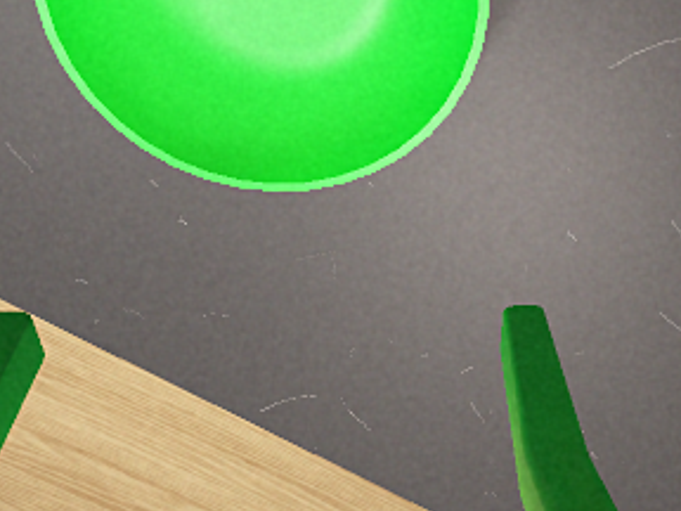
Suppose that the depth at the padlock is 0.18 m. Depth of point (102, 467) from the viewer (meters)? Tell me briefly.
About 1.858 m from the camera.

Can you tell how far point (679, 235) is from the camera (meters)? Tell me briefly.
The camera is 0.33 m from point (679, 235).

